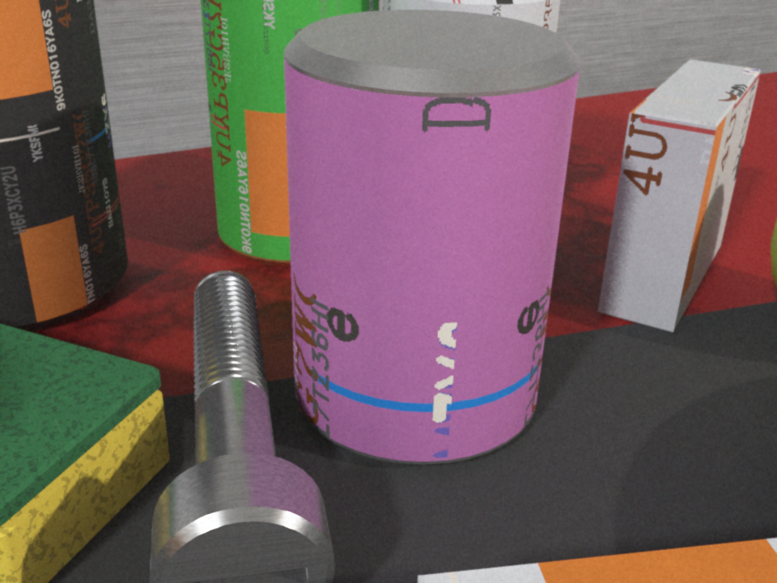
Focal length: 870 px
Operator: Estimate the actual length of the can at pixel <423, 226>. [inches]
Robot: Roughly 4.9 inches.
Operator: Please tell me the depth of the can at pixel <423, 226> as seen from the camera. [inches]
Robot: Around 8 inches.
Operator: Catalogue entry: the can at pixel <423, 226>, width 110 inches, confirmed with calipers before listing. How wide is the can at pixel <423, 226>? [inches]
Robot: That 110 inches doesn't fit this picture. I'd estimate 2.7 inches.
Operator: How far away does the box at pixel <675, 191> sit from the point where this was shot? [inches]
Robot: About 11.3 inches.
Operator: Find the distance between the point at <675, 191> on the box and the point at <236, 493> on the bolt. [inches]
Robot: I'd say 7.2 inches.
